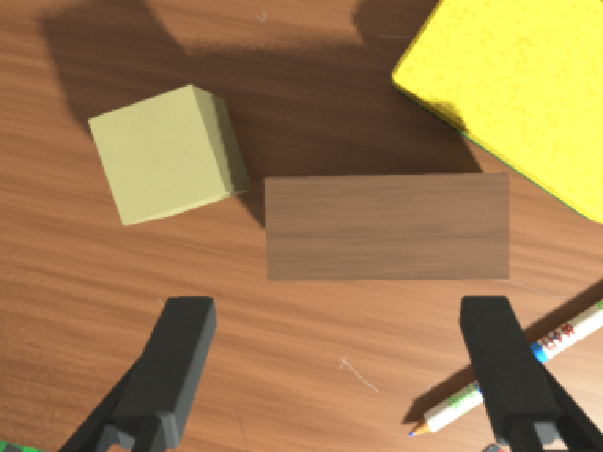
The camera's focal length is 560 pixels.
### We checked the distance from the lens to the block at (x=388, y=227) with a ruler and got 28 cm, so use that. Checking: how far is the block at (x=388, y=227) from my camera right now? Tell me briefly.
28 cm.

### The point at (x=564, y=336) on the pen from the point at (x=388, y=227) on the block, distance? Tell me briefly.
14.1 cm

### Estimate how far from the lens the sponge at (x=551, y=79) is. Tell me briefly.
29.3 cm.

